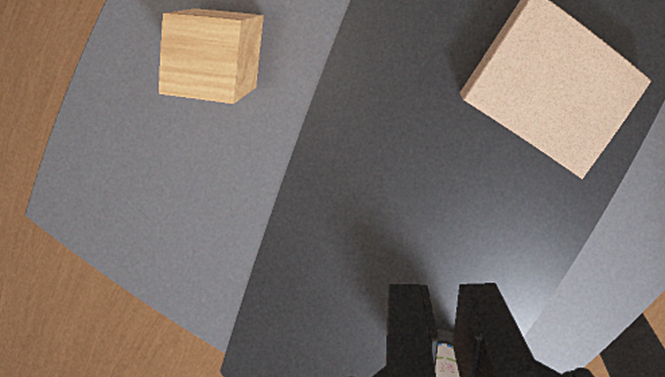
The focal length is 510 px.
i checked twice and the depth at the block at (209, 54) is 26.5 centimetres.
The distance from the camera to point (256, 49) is 29.8 centimetres.
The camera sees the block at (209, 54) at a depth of 26.5 centimetres.
